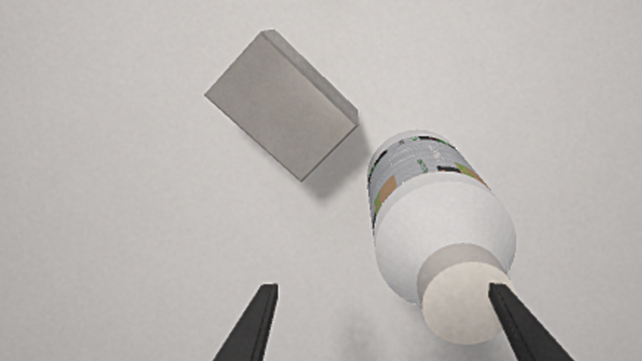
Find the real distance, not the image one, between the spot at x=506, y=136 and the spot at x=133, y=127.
~8.2 in

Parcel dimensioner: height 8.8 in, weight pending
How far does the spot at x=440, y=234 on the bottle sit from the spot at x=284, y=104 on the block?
~3.8 in

